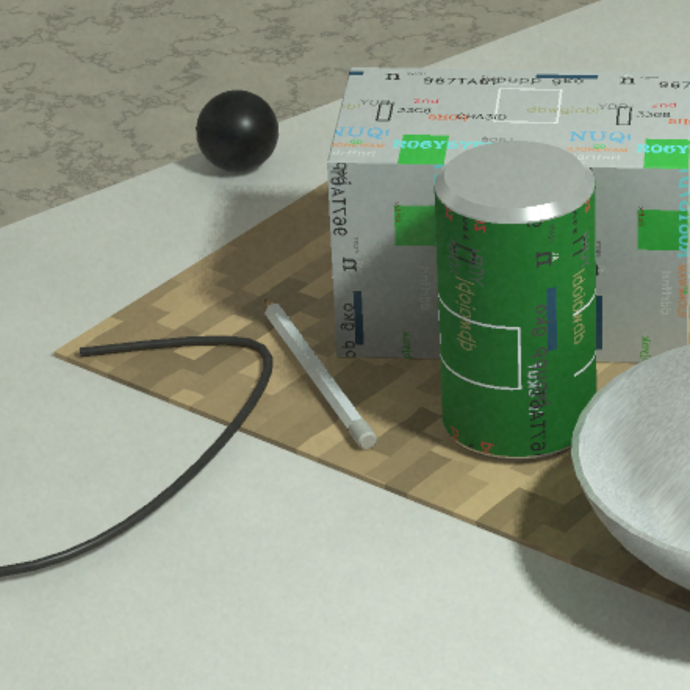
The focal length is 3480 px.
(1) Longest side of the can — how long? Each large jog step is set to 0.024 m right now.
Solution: around 0.13 m
